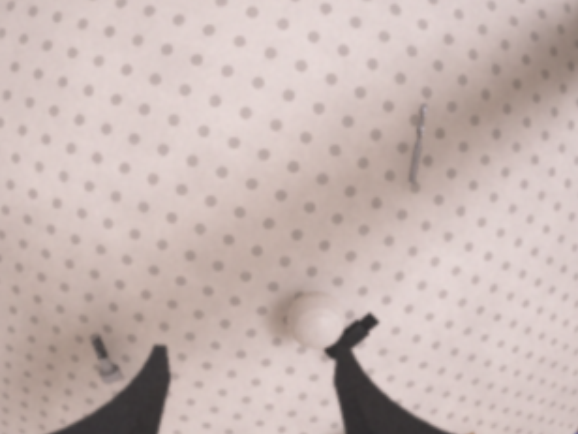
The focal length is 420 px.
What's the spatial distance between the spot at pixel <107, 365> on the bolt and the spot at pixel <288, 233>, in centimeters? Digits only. 18.6
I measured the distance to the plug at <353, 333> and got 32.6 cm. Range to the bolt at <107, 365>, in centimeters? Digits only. 31.4
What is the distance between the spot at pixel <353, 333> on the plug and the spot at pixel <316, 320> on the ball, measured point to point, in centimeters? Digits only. 5.7
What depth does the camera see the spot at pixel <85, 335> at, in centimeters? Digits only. 31.9
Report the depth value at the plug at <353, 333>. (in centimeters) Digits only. 32.6
